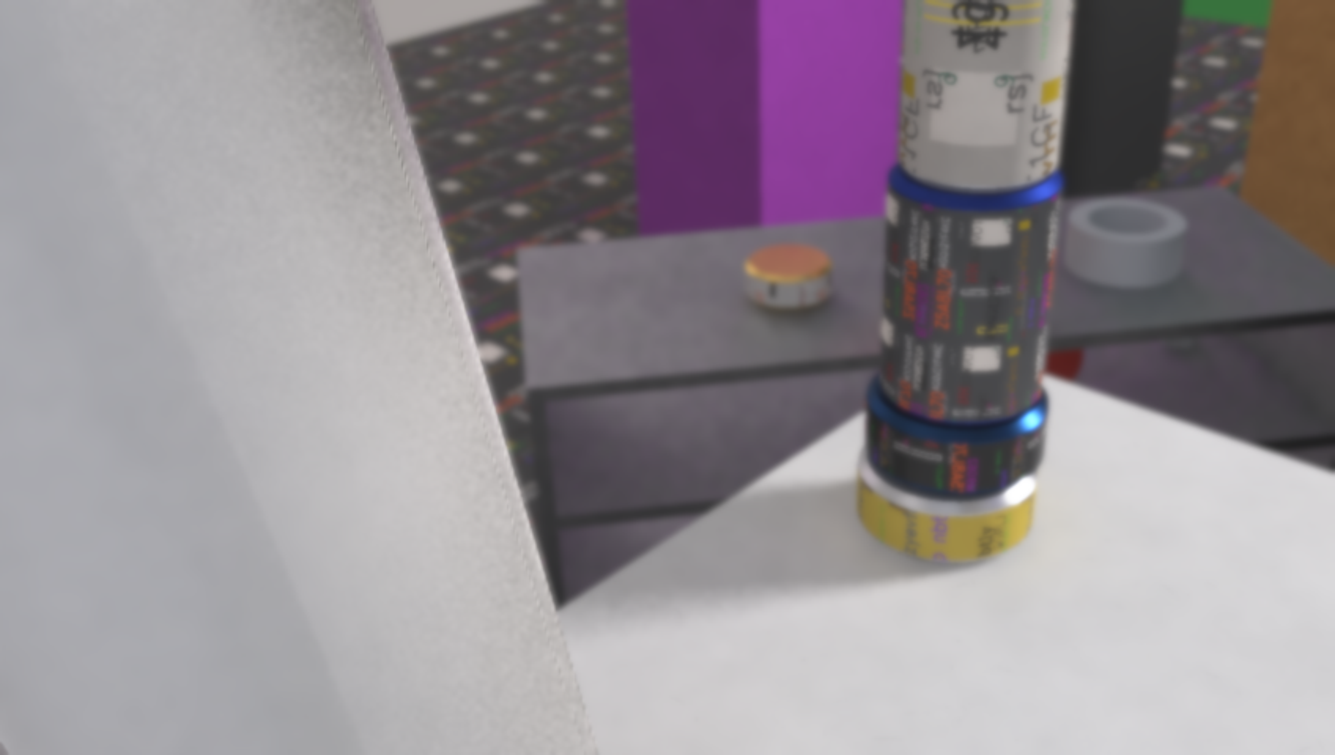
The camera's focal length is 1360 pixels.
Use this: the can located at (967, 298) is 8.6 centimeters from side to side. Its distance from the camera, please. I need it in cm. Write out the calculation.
True size ~ 8.6 cm, as given
Edge pixels: (884, 291), (1051, 299)
Apparent size = sqrt((1051 - 884)**2 + (299 - 291)**2) = 167 px
Depth = focal length * true size / apparent size = 1360 * 8.6 / 167 = 70.0 cm
